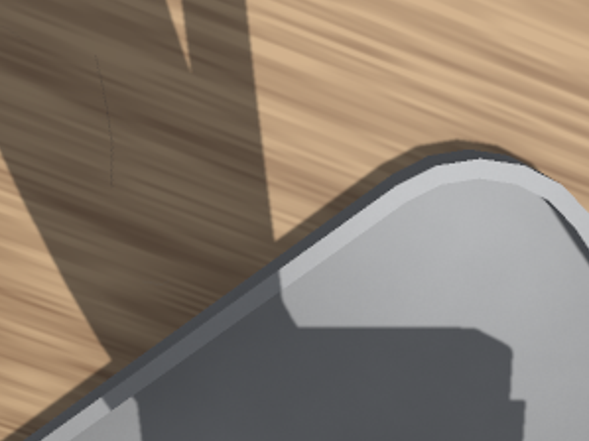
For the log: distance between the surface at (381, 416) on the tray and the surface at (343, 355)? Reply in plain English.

A straight line from the surface at (381, 416) on the tray to the surface at (343, 355) would be 0.8in long.

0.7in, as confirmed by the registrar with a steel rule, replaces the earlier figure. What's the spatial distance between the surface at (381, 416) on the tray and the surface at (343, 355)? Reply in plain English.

Measured in 3D, the distance from the surface at (381, 416) on the tray to the surface at (343, 355) is 0.7in.

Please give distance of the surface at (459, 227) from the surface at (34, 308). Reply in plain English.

The direct distance between the surface at (459, 227) and the surface at (34, 308) works out to 3.9in.

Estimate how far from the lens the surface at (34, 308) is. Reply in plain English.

The camera sees the surface at (34, 308) at a depth of 6.1in.

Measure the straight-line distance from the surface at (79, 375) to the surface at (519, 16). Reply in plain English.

Taking depth into account, the surface at (79, 375) and the surface at (519, 16) are 5in apart.

